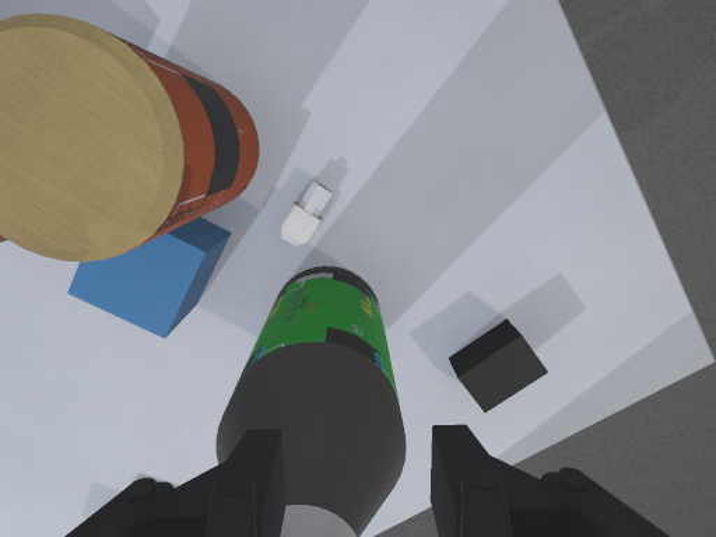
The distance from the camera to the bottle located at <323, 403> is 13.3 cm.
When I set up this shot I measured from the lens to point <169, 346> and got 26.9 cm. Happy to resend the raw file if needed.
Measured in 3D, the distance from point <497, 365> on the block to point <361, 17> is 19.5 cm.
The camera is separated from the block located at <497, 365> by 25 cm.
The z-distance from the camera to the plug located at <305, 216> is 23.9 cm.
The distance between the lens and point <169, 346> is 26.9 cm.
